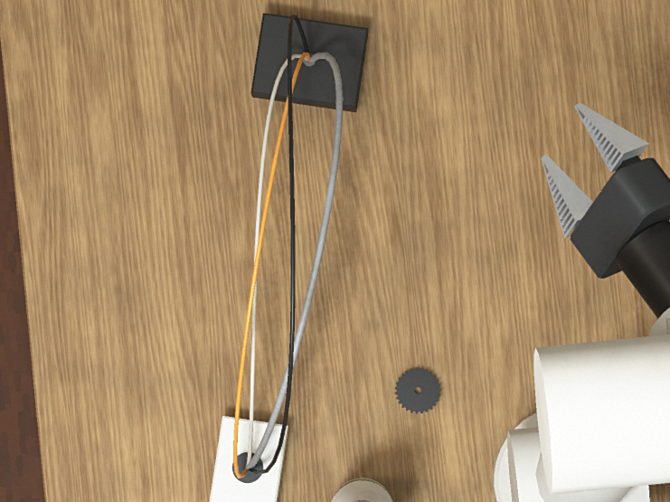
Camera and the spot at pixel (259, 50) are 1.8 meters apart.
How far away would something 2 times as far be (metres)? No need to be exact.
3.6
